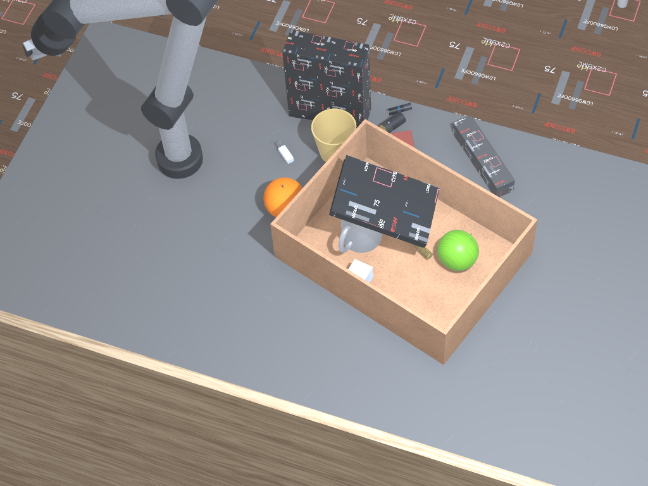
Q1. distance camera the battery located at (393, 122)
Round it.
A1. 10 ft

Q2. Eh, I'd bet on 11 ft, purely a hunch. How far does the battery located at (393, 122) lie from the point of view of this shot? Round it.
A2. 10 ft

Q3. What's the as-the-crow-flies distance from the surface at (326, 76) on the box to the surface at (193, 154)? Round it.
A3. 1 ft

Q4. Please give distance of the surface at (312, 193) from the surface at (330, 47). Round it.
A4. 1 ft

